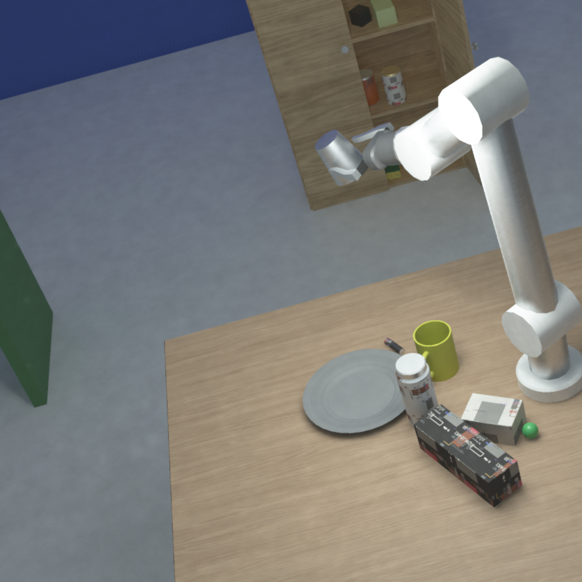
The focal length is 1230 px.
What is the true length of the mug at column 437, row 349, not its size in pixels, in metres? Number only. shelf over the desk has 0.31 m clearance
0.12
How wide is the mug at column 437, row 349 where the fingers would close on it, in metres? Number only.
0.07
